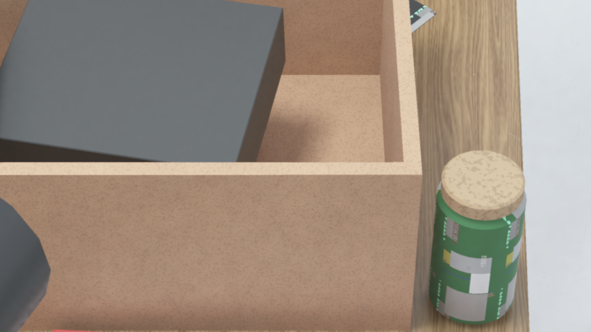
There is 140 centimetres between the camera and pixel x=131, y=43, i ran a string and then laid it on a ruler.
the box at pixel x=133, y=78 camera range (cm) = 138
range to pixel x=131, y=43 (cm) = 140
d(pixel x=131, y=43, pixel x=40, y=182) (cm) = 18
